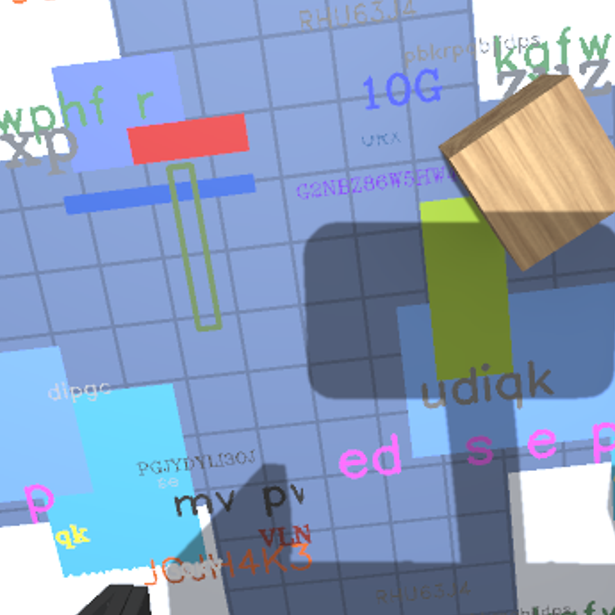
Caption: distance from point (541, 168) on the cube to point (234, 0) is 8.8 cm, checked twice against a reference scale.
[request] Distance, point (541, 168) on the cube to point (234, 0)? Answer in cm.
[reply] 8.8 cm
